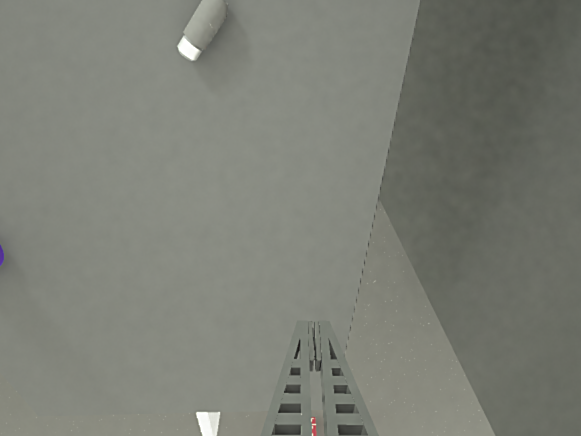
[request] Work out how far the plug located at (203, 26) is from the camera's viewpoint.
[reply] 23.1 centimetres.
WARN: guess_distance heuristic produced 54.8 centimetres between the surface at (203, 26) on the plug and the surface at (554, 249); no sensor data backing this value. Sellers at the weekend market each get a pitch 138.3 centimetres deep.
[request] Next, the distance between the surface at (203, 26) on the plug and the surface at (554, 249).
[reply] 55.1 centimetres.
